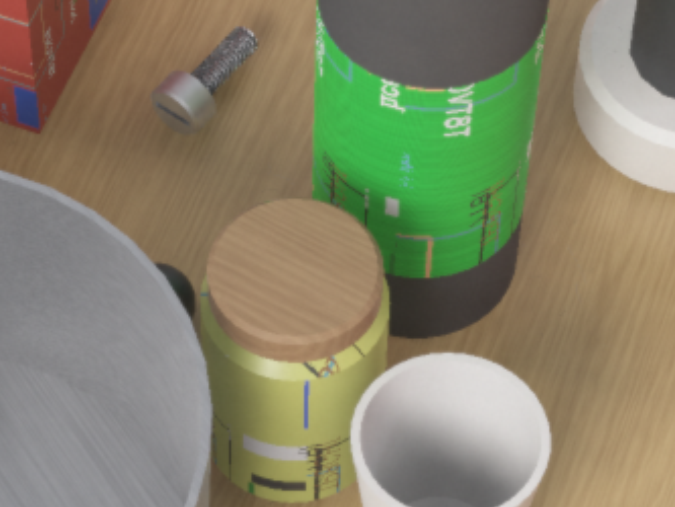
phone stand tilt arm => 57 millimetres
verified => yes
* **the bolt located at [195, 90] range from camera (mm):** 1170
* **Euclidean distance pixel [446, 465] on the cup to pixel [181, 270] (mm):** 135
